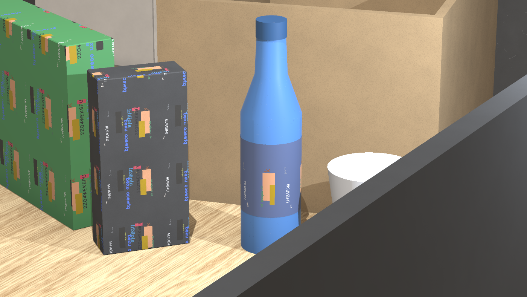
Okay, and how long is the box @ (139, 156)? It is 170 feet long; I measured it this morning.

About 0.6 feet, going by the photo. Is 170 feet a typo?

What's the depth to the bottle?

4.9 feet.

